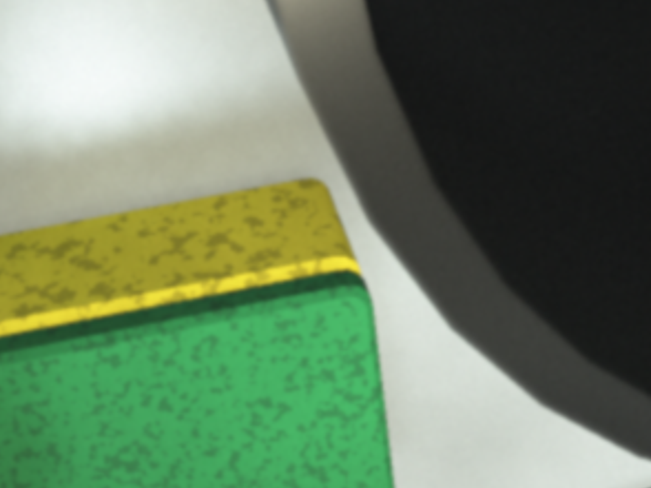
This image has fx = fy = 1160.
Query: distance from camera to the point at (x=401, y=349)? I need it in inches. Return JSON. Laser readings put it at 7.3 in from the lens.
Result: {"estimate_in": 7.3}
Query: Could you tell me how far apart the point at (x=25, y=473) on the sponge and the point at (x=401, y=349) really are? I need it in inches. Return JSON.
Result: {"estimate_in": 2.6}
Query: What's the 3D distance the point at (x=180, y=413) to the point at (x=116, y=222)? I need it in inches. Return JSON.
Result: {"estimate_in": 1.2}
